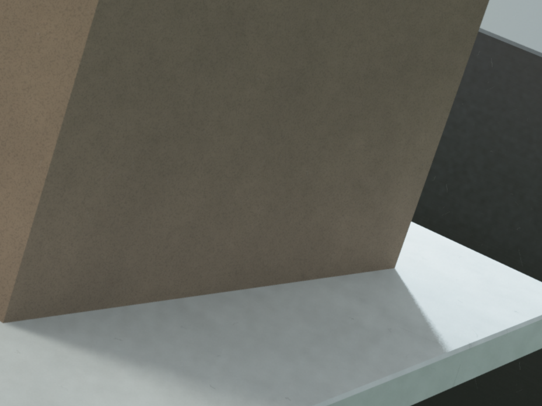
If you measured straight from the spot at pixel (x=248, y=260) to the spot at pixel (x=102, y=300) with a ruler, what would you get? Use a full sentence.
The distance from the spot at pixel (x=248, y=260) to the spot at pixel (x=102, y=300) is 0.129 m.
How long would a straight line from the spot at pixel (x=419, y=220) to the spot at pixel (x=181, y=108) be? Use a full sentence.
Between the spot at pixel (x=419, y=220) and the spot at pixel (x=181, y=108), the distance is 0.661 m.
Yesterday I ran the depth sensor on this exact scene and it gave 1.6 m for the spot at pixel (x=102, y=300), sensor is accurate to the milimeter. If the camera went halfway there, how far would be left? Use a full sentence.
It works out to 0.8 m.
